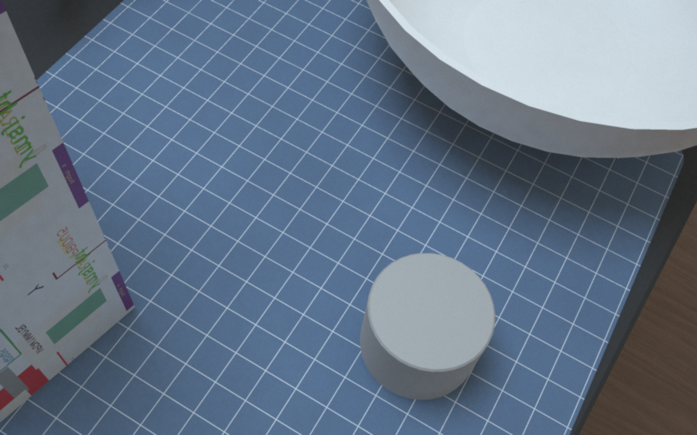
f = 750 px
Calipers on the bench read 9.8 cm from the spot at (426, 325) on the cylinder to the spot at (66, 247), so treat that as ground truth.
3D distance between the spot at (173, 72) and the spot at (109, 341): 11 cm
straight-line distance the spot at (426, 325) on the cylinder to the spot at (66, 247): 9.8 cm
